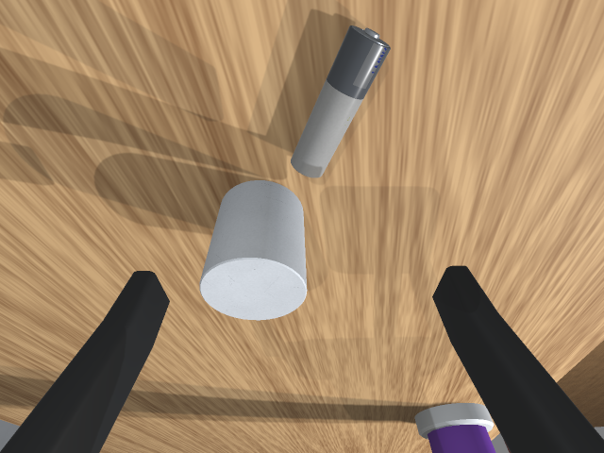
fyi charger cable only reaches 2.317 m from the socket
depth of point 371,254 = 0.172 m
